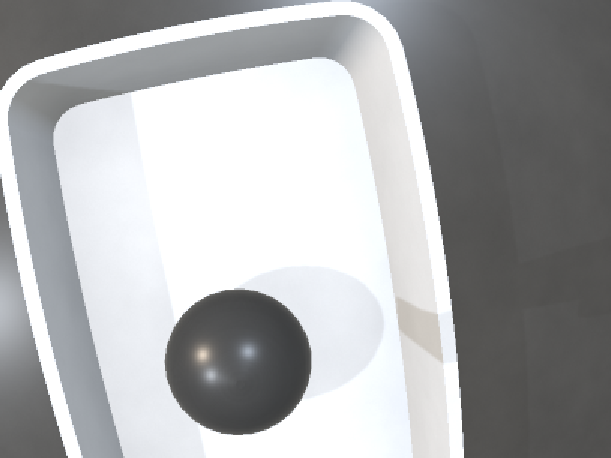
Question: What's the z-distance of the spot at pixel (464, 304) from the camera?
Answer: 28.7 centimetres

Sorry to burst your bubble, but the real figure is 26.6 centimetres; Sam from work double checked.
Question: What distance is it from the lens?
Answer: 26.6 centimetres

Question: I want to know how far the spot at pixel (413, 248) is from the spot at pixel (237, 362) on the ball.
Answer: 8.6 centimetres

